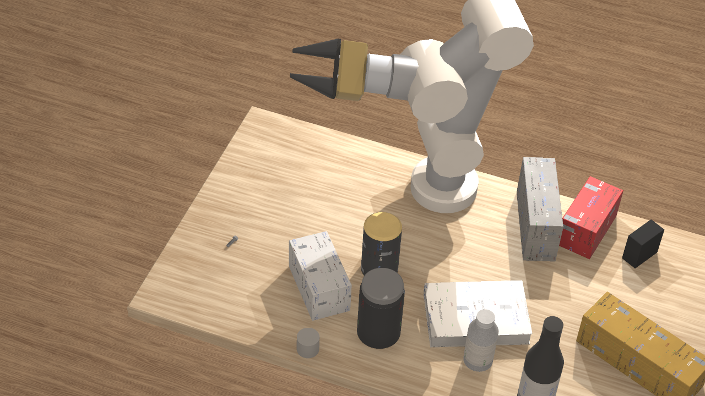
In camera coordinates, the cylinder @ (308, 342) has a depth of 2.25 metres.
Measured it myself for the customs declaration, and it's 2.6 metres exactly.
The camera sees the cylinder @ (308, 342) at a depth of 2.6 metres.
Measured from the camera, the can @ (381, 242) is 2.66 metres away.
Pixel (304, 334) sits 2.61 metres from the camera.
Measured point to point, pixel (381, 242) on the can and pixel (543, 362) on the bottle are 0.43 metres apart.
